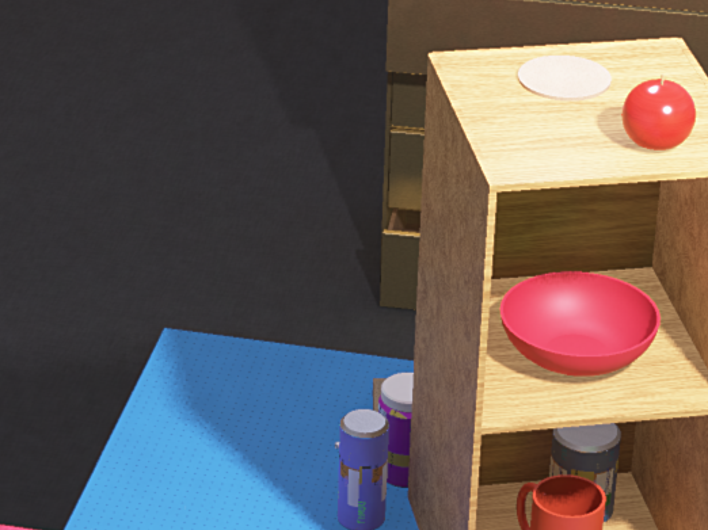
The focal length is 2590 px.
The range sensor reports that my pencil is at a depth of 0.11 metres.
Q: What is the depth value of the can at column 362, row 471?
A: 2.8 metres
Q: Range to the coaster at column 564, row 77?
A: 2.58 metres
